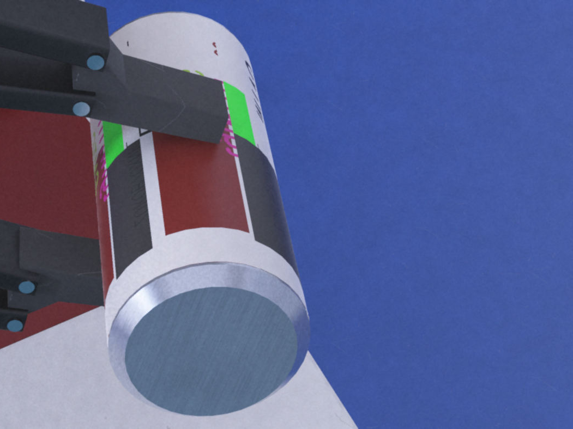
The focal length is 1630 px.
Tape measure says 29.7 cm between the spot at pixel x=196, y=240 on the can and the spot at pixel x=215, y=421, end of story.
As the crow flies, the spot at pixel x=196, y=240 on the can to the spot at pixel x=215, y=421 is 29.7 cm.
